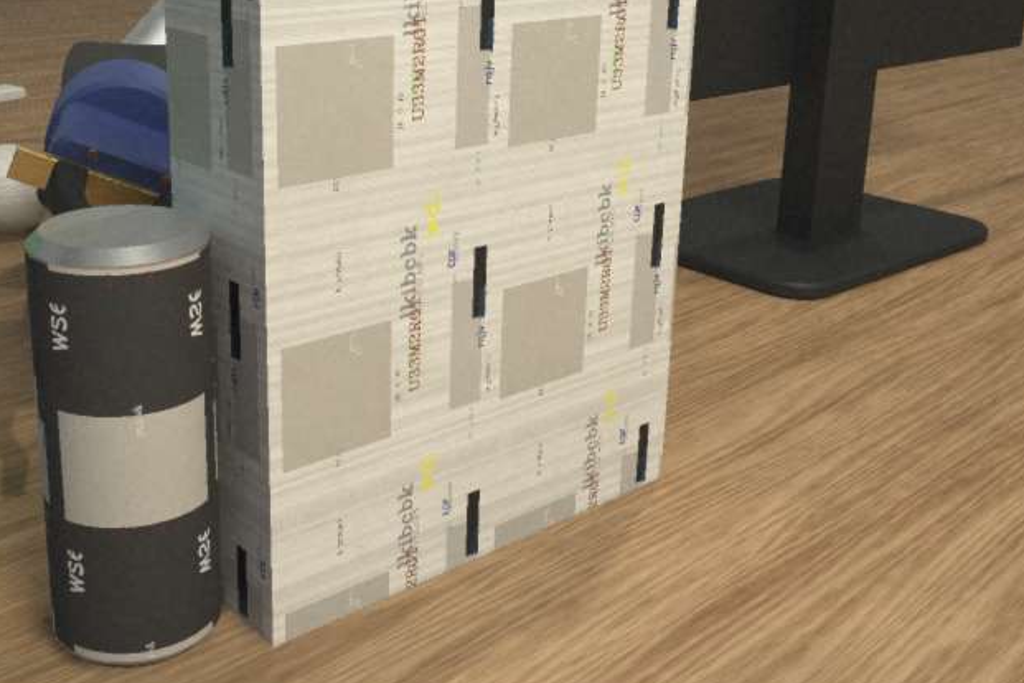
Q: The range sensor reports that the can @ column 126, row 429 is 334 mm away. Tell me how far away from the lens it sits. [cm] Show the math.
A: Distance from the camera = 33.4 cm (your figure)
So the depth is 33.4 cm.
